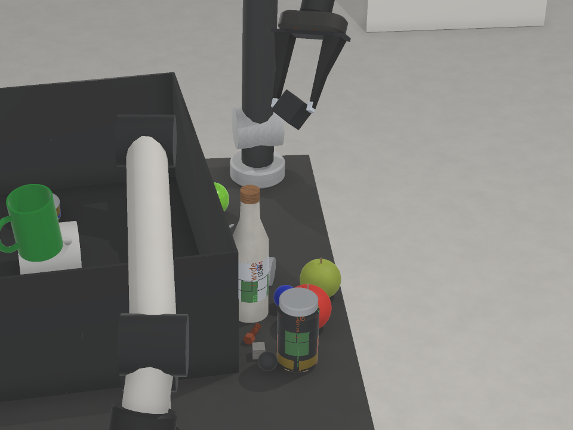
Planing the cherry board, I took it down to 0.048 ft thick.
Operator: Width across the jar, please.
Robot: 0.2 ft
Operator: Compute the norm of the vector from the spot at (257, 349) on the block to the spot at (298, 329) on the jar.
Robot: 0.3 ft
